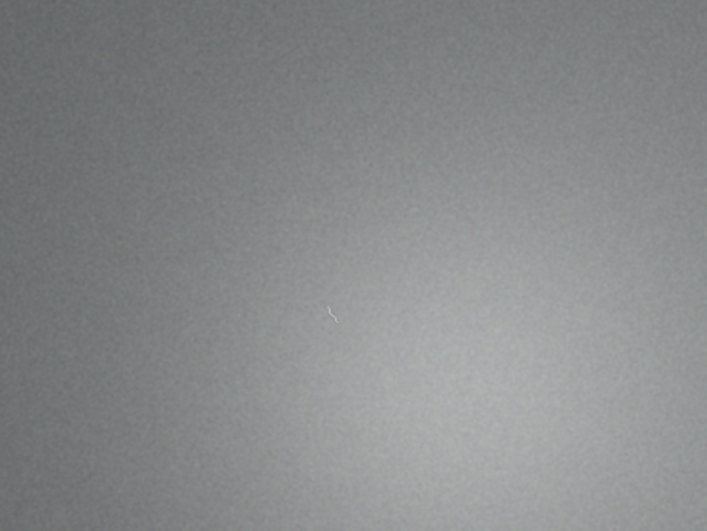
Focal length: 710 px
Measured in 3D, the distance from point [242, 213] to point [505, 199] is 13.6 centimeters.
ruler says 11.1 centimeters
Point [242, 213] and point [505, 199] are 11.1 centimeters apart.
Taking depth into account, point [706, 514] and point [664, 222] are 11.8 centimeters apart.
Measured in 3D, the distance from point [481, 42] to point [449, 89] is 3 centimeters.
